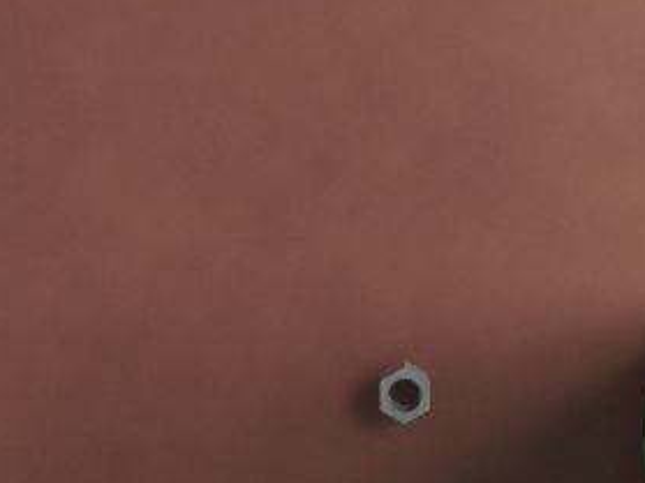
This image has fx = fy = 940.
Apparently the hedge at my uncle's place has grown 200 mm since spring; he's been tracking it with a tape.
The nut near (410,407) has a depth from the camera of 252 mm.
